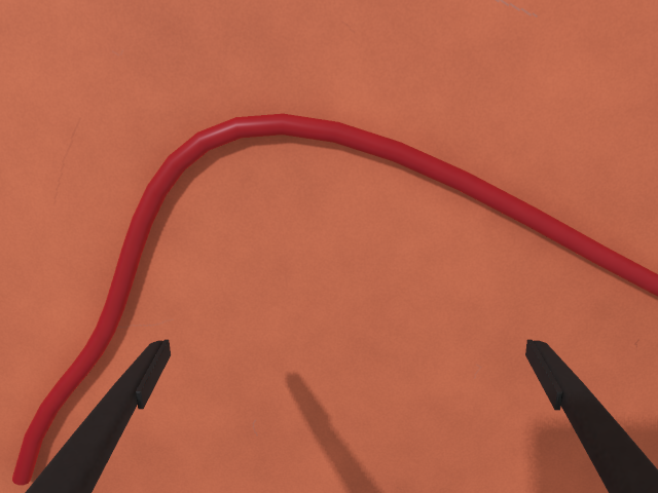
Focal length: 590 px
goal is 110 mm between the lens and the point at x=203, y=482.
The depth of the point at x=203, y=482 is 207 mm.
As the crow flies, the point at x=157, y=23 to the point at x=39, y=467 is 155 mm.
